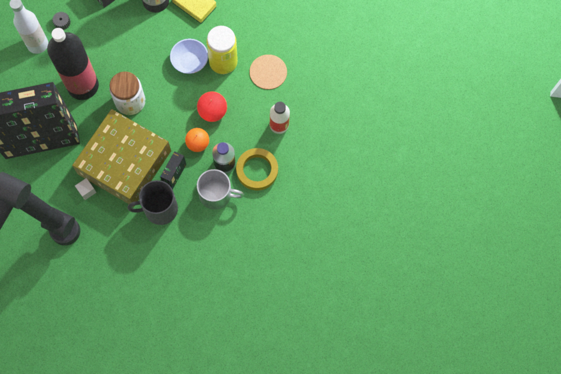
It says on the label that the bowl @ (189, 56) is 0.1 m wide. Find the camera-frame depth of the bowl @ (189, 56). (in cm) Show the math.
True size ≈ 10.0 cm (as stated)
Edges: (170, 56), (207, 56)
Apparent size = 207 - 170 = 37 px
Focal length ≈ 890 px
Depth = focal length × true size / apparent size = 890 × 10.0 / 37 = 240.5 cm
